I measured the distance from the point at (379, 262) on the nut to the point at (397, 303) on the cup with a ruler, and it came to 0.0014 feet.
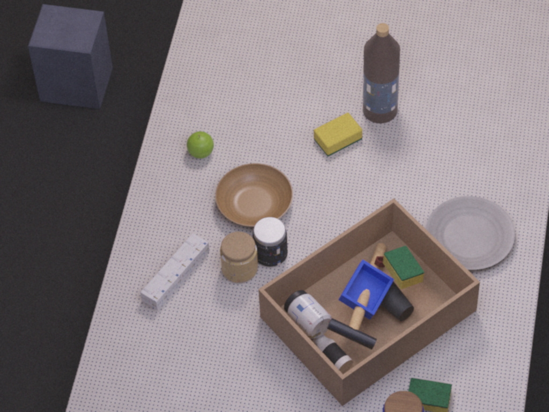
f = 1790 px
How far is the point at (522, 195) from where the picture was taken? About 14.1 feet
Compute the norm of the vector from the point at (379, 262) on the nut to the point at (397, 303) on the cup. About 0.4 feet, going by the photo. Is 0.0014 feet a typo?
